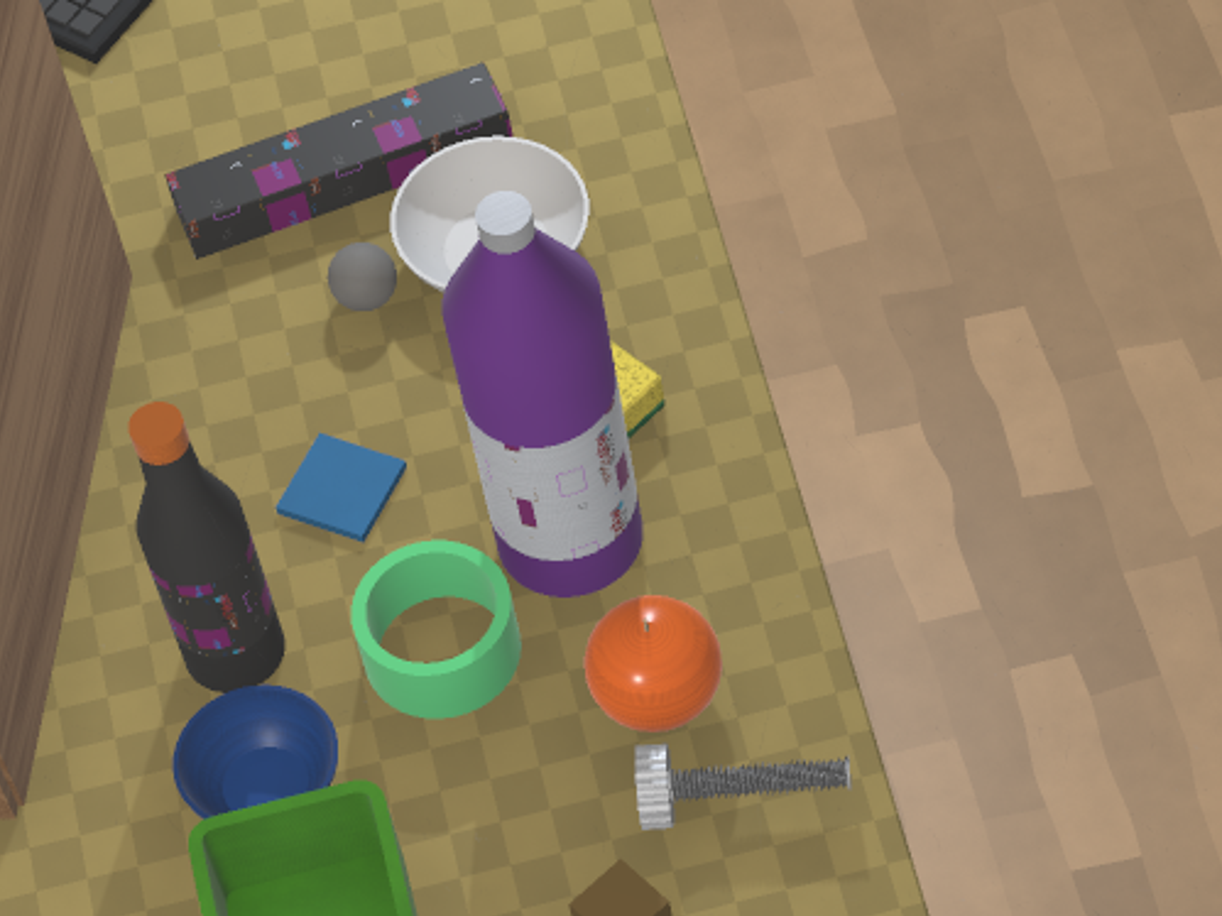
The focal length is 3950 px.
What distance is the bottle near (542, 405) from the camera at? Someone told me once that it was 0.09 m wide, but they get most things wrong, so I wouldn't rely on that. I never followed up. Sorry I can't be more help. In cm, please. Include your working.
Real size ~ 8.6 cm
Edge pixels: (463, 408), (615, 378)
Size in the image = sqrt((615 - 463)**2 + (408 - 378)**2) = 155 px
Depth = focal length * real size / size in the image = 3950 * 8.6 / 155 = 219.2 cm
